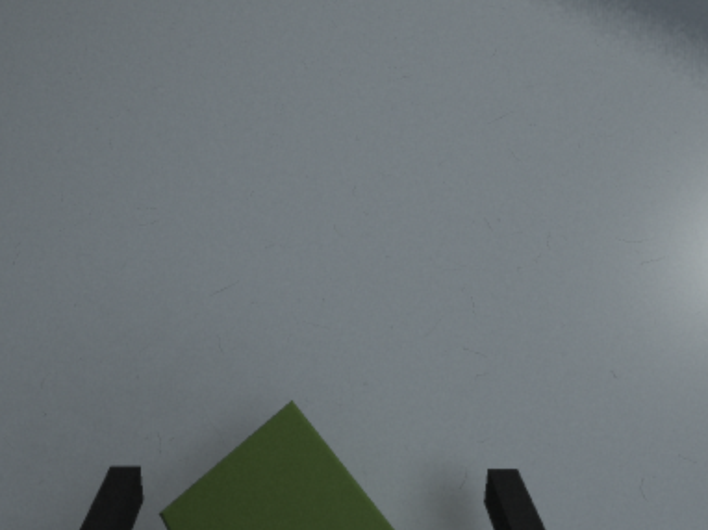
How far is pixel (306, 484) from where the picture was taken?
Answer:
15 cm
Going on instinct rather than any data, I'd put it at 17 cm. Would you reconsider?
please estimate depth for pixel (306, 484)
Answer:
15 cm
